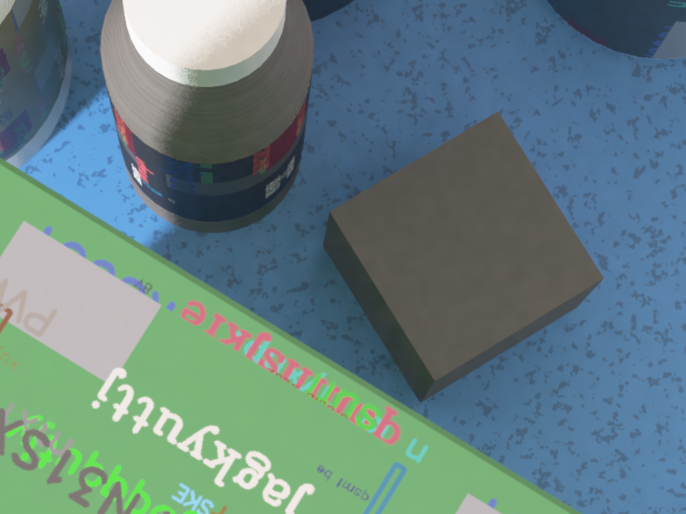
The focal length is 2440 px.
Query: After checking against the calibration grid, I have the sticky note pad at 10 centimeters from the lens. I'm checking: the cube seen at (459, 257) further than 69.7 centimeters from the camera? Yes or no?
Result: No.
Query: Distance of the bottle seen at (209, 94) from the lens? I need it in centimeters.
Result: 46 centimeters.
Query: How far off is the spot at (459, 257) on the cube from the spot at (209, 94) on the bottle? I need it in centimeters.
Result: 8.9 centimeters.
